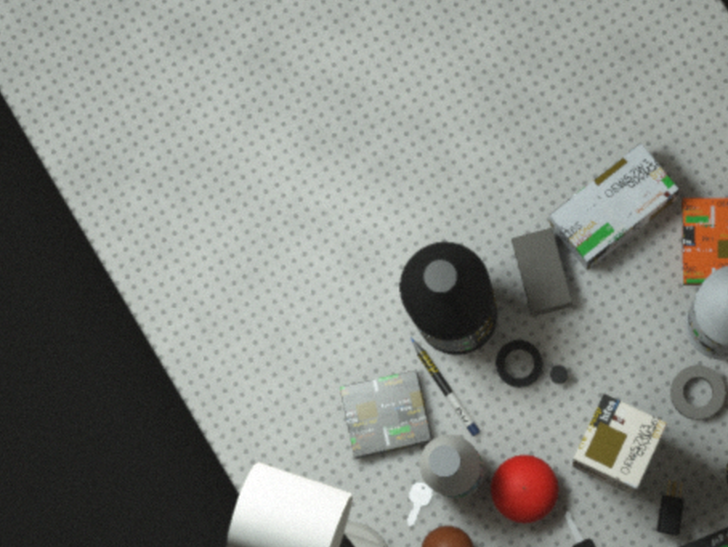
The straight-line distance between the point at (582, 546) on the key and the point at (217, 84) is 0.6 m.
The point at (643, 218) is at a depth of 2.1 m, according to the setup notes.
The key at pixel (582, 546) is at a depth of 2.1 m.
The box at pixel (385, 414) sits 2.1 m from the camera.
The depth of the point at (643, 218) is 2.1 m.
